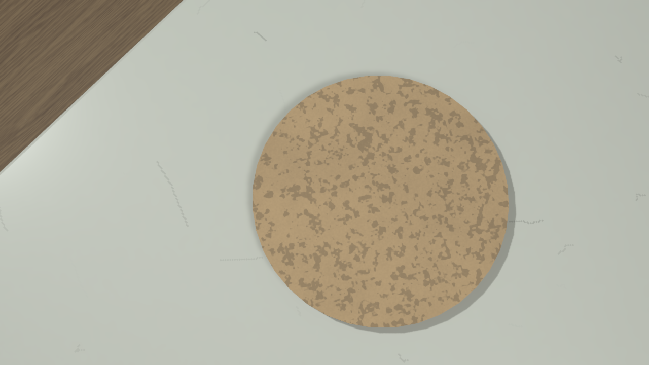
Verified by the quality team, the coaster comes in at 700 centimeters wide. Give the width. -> It looks closer to 9.4 centimeters, so I'd double-check that 700 centimeters.
